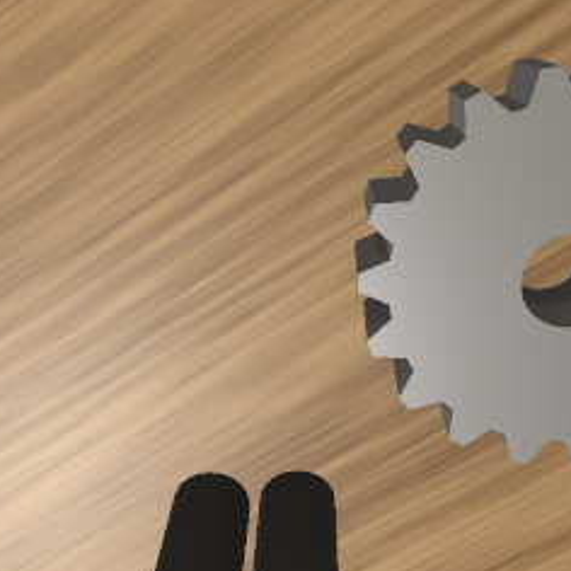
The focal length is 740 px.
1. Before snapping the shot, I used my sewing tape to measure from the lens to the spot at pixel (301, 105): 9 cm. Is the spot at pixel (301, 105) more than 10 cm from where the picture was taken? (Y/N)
N
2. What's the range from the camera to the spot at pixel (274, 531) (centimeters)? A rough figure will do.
9 cm
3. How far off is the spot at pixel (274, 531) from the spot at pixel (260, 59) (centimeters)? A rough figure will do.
6 cm
